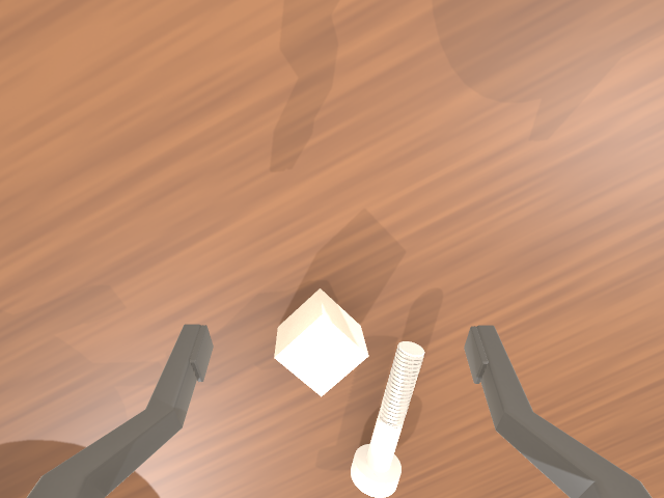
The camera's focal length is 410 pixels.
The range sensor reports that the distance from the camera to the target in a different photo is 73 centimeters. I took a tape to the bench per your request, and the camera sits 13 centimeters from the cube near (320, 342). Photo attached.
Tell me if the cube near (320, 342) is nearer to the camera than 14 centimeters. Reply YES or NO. YES.
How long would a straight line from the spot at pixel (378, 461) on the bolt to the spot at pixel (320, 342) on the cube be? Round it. ~6 centimeters.
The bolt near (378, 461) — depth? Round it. ~16 centimeters.
